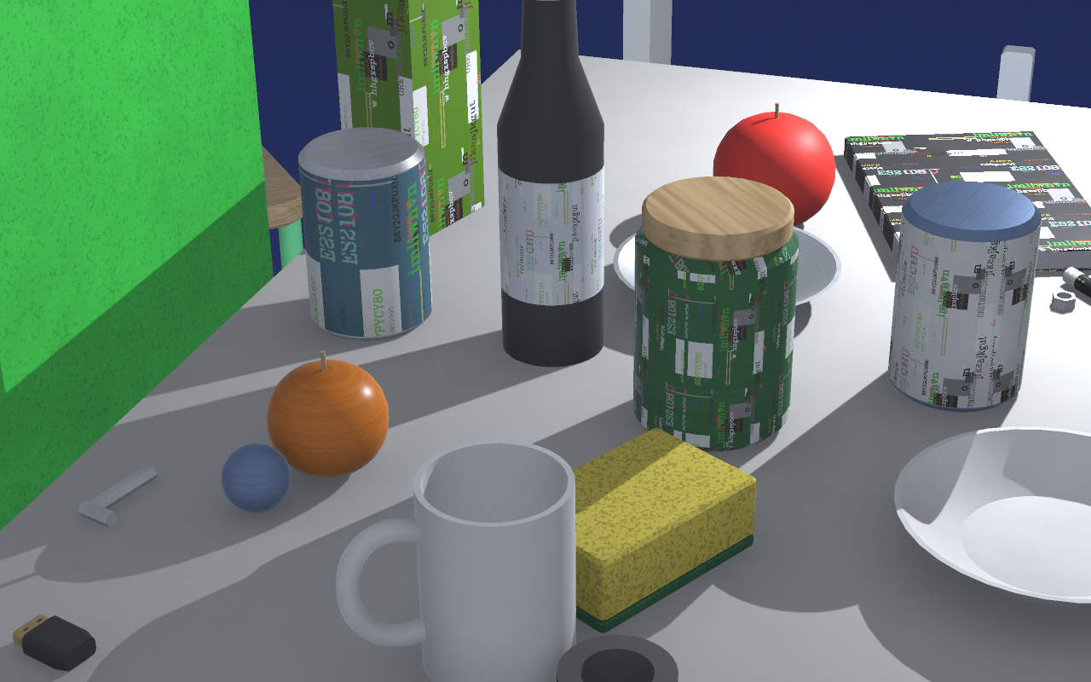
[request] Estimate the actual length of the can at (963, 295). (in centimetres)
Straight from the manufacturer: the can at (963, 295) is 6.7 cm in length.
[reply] 6.7 cm
